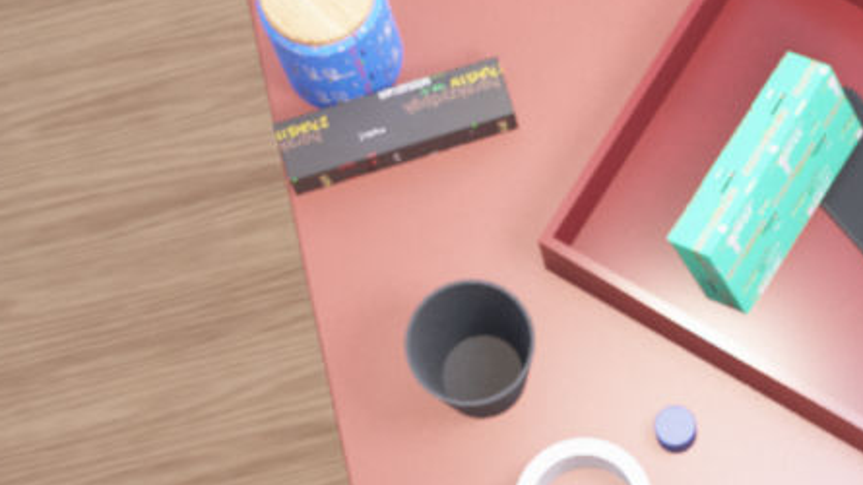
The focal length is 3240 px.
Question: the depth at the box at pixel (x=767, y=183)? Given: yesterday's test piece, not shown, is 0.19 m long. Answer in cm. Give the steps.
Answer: Actual span ≈ 17.8 cm
Edge pixels: (700, 287), (835, 78)
Span in pixels = √((835 − 700)² + (287 − 78)²) = 249 px
Distance = focal length × actual span / span in pixels = 3240 × 17.8 / 249 = 231.6 cm
